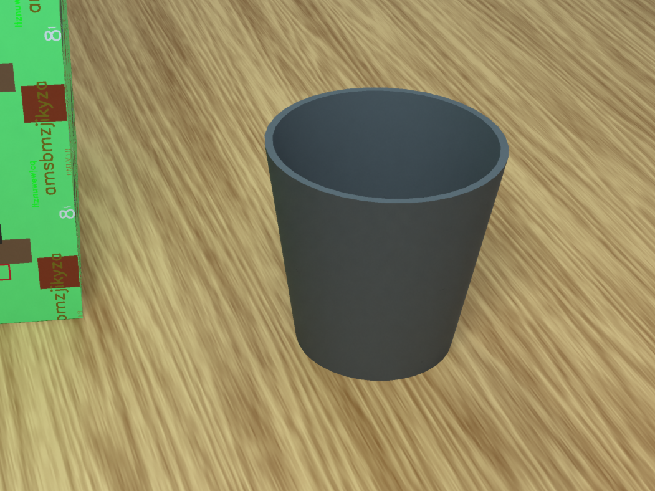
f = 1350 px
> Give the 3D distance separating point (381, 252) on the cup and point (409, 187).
79 millimeters
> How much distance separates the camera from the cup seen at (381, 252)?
483 millimeters
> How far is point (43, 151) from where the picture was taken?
511 millimeters
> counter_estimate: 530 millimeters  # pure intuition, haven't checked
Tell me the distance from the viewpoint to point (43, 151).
511 millimeters
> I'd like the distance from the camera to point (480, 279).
590 millimeters
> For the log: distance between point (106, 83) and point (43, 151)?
237 millimeters
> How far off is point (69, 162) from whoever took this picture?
515 millimeters
